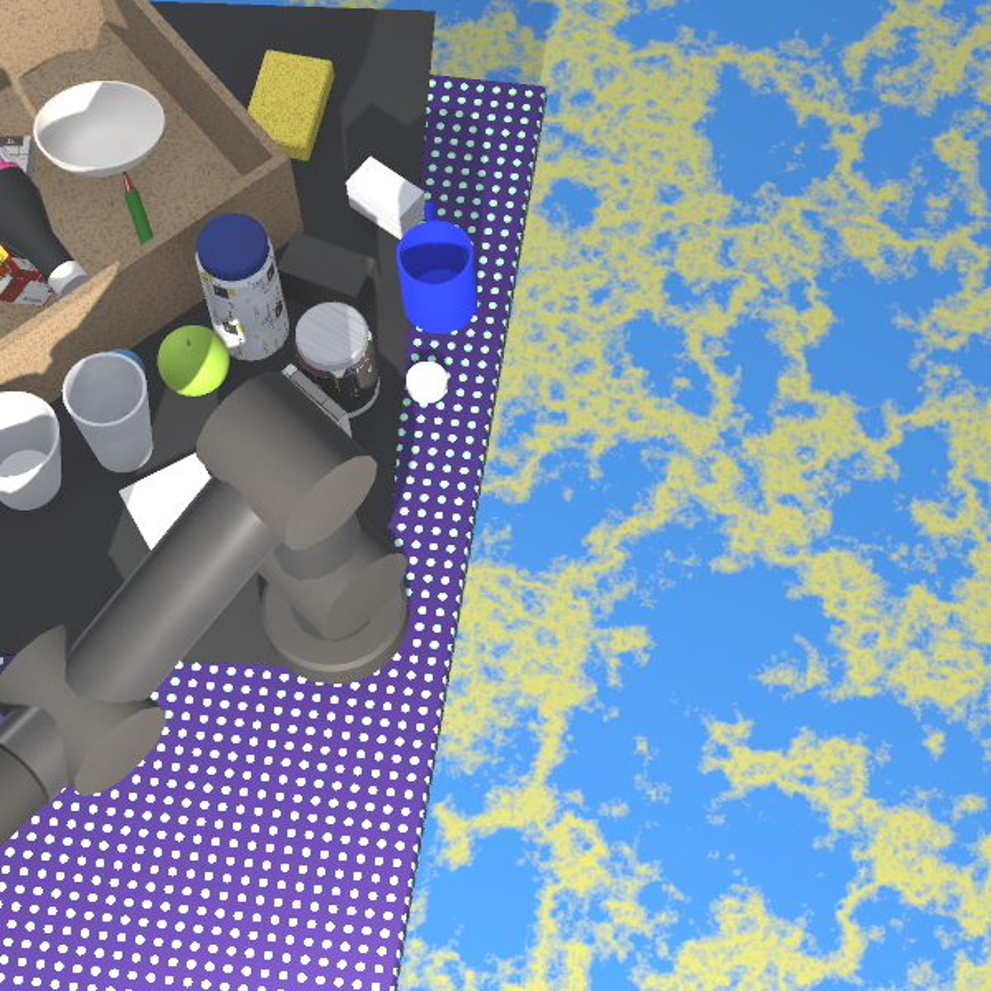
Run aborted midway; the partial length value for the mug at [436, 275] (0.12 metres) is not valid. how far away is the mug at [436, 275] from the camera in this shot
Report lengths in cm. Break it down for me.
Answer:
Real size ~ 11.4 cm
Endpoints: (429, 202), (443, 333)
Size in the image = sqrt((443 - 429)**2 + (333 - 202)**2) = 132 px
Focal length ~ 3150 px
Distance = focal length * real size / size in the image = 3150 * 11.4 / 132 = 272.0 cm
